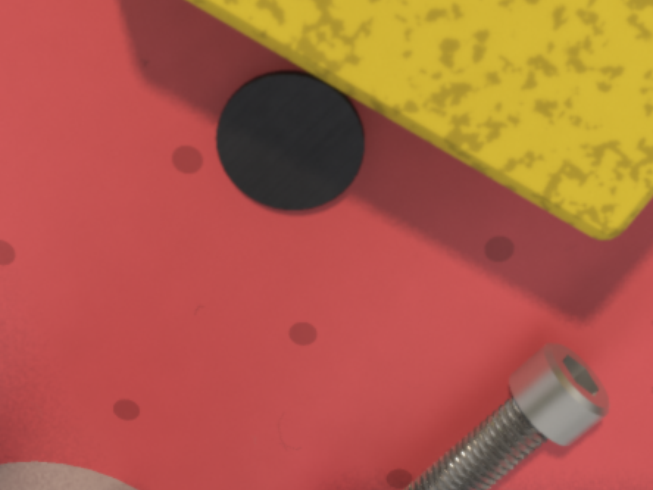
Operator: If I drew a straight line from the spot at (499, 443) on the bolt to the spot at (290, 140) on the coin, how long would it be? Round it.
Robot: approximately 0.06 m
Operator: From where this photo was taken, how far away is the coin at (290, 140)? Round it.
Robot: approximately 0.14 m
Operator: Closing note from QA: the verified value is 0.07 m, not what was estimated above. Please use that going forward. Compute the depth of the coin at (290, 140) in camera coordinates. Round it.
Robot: 0.07 m
